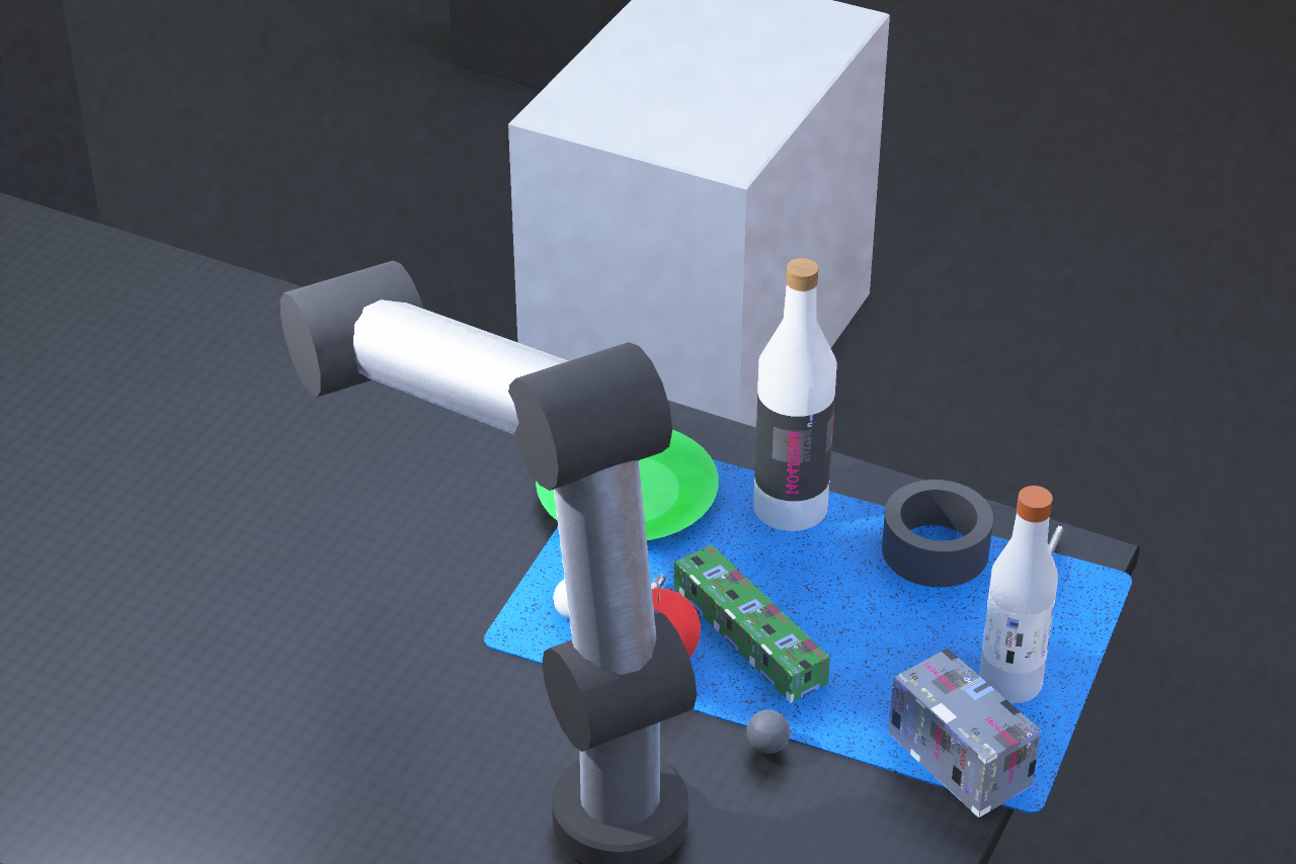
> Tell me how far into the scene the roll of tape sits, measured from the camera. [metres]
2.37 m
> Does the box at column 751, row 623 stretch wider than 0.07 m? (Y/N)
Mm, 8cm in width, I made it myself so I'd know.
Y
